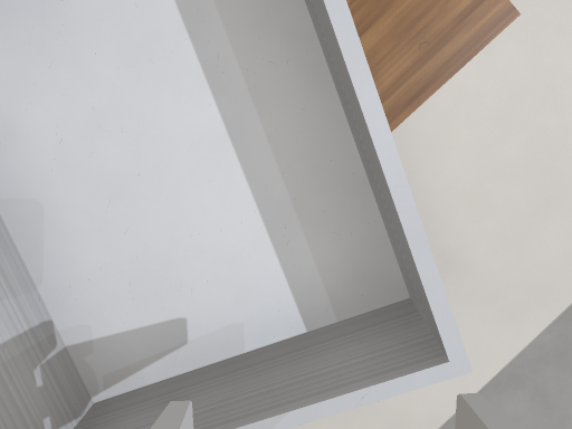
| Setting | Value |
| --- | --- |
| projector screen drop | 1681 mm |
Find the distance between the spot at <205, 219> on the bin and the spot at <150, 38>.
about 91 mm
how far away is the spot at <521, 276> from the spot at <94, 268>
about 221 mm
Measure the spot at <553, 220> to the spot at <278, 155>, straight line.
about 140 mm
